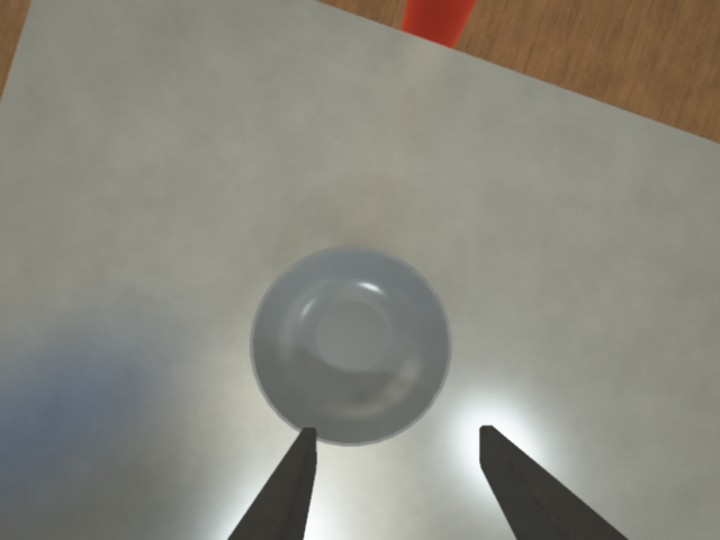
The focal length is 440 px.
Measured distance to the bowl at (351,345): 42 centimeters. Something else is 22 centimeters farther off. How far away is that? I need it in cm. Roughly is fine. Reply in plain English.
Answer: That would be 64 centimeters.
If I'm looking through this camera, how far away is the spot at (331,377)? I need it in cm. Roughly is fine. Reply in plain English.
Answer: Along the camera's viewing axis, the spot at (331,377) is 42 centimeters out.
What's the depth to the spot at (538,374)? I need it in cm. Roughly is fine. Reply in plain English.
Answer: Relative to the camera, the spot at (538,374) sits at a depth of 43 centimeters.
